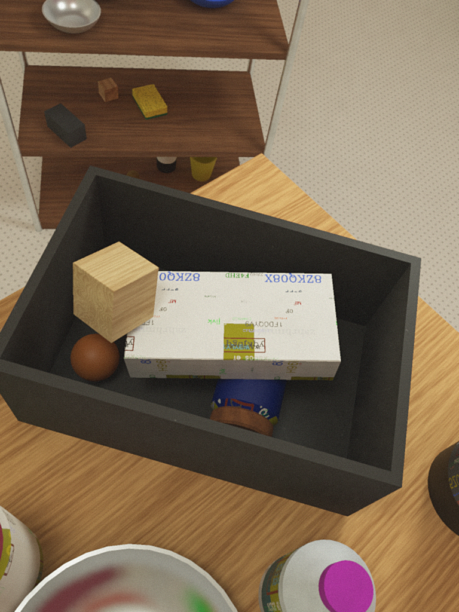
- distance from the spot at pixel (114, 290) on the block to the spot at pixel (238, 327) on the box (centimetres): 10.9
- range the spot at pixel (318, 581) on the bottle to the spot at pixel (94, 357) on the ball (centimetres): 25.2
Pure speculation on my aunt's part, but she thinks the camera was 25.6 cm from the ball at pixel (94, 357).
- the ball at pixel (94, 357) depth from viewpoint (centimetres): 47.4
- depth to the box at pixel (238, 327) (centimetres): 44.4
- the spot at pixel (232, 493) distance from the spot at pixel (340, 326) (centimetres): 20.3
